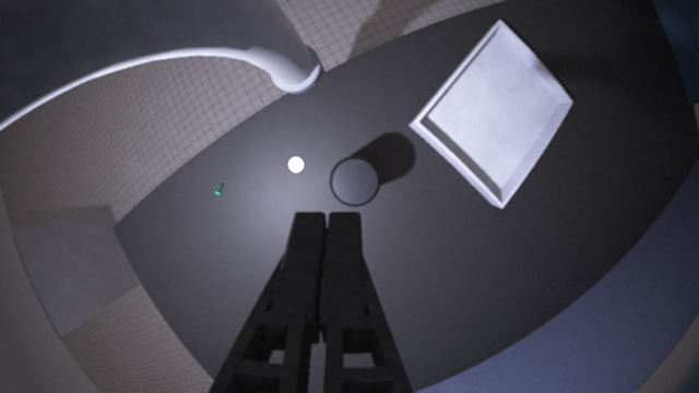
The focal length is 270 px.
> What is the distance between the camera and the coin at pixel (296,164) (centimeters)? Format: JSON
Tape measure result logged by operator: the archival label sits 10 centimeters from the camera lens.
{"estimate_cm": 46.1}
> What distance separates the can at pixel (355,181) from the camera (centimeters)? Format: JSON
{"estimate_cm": 34.2}
